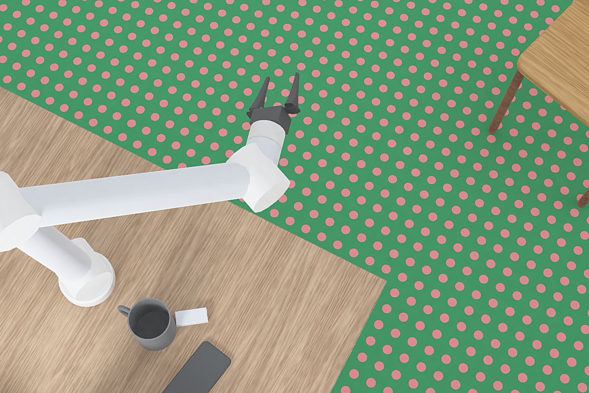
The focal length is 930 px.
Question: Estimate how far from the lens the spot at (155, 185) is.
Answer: approx. 161 cm

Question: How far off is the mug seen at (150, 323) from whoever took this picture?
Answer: approx. 198 cm

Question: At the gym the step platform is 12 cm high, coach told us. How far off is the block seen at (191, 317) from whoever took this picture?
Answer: approx. 197 cm

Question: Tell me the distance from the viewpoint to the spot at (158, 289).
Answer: approx. 201 cm

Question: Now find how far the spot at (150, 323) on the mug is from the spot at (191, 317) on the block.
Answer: approx. 9 cm

